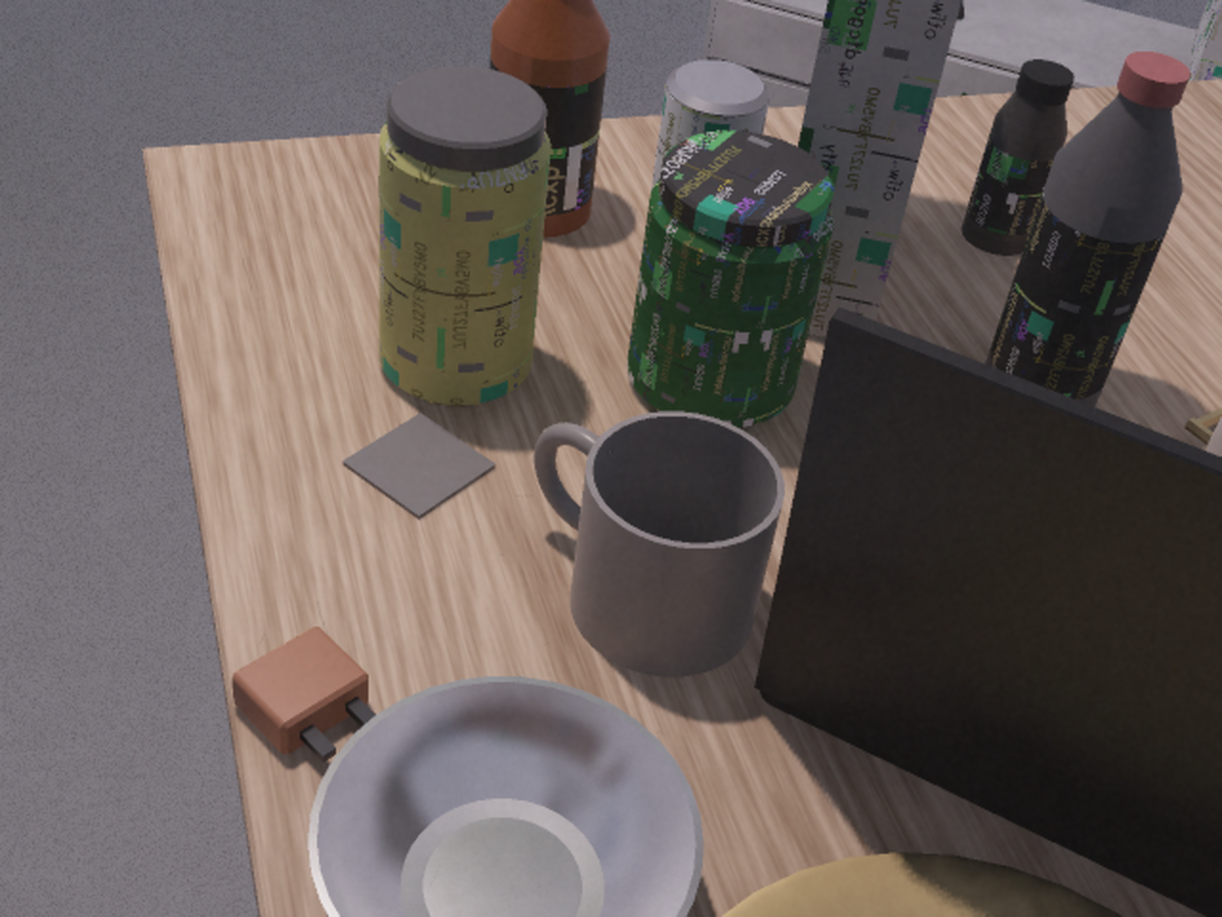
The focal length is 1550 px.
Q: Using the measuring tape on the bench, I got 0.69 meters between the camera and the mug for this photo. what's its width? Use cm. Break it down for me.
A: Depth ~ 69.0 cm (as stated)
Edge pixels: (575, 554), (774, 532)
Apparent span = sqrt((774 - 575)**2 + (554 - 532)**2) = 200 px
Actual span = depth * apparent span / focal length = 69.0 * 200 / 1550 = 8.9 cm
